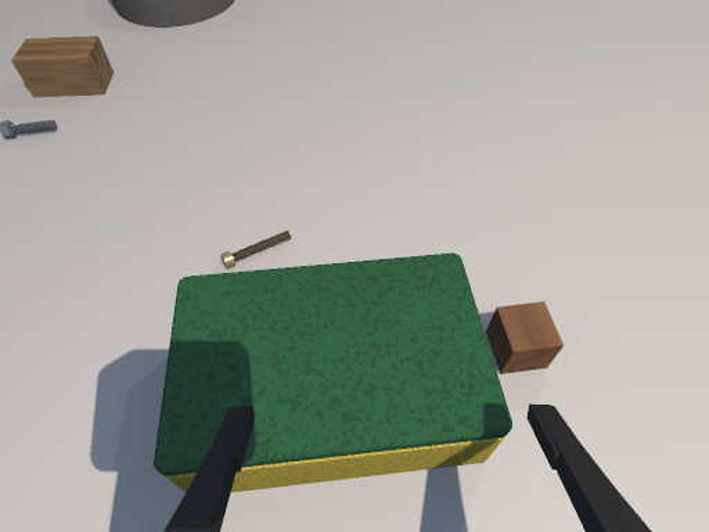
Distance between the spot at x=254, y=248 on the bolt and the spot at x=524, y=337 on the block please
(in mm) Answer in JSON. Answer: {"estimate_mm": 129}
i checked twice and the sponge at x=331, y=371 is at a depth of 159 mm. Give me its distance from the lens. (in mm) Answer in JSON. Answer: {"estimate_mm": 159}
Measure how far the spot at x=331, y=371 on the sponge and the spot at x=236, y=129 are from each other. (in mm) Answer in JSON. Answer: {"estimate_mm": 194}
